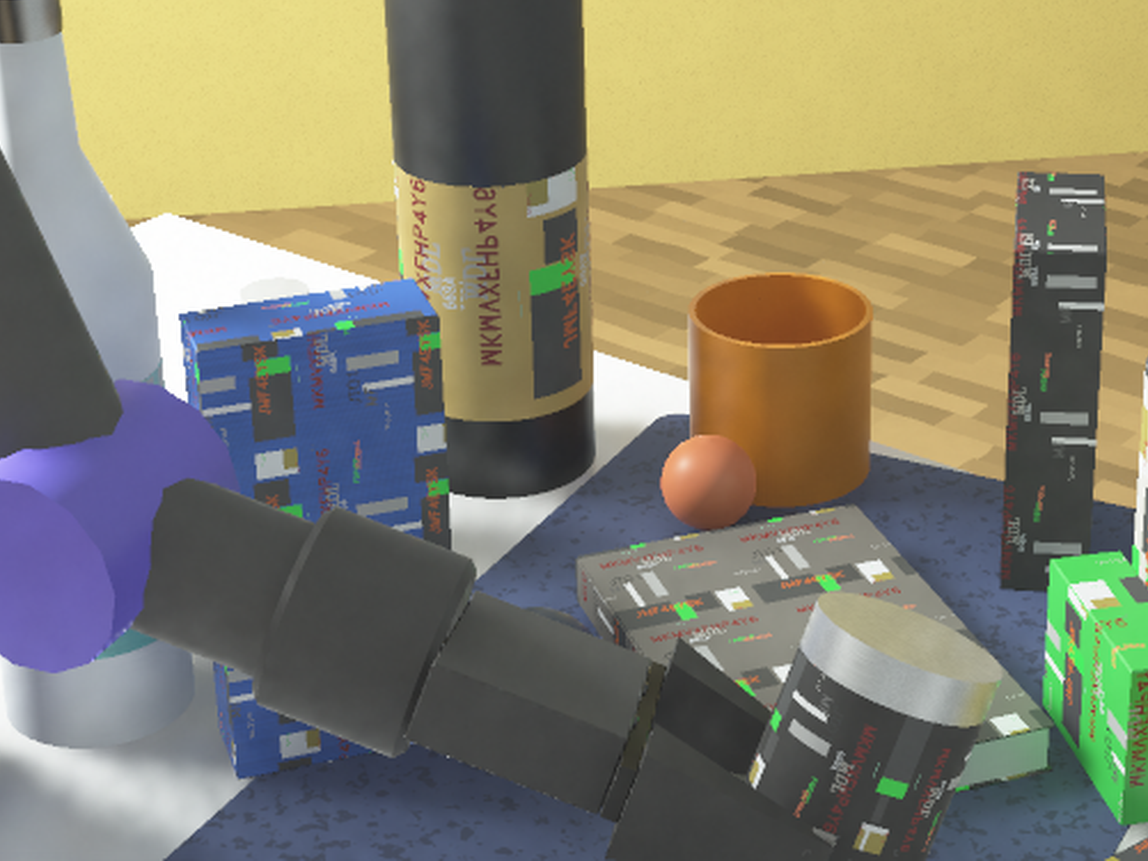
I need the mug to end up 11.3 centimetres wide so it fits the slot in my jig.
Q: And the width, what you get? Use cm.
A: 8.1
